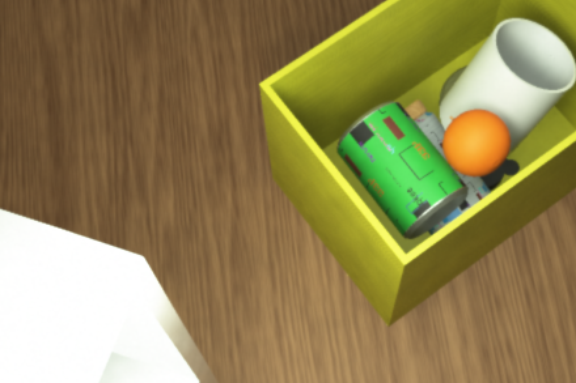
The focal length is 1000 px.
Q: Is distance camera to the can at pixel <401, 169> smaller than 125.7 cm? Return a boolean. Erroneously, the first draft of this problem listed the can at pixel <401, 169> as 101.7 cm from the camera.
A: True.
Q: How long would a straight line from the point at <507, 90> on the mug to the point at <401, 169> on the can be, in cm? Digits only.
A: 11.9
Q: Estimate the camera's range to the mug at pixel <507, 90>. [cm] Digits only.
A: 88.6
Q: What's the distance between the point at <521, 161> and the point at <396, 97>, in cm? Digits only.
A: 15.1
